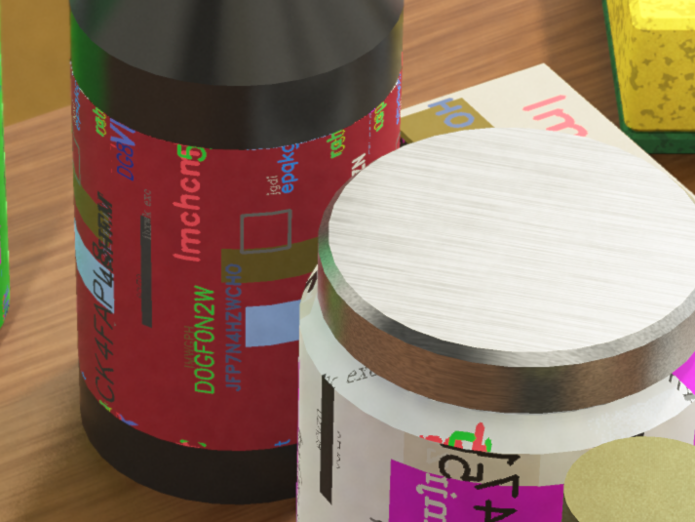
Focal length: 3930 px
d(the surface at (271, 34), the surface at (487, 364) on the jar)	91 mm.
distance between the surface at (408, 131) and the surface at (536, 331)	164 mm.
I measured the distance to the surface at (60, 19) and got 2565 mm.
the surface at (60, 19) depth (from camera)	2565 mm.
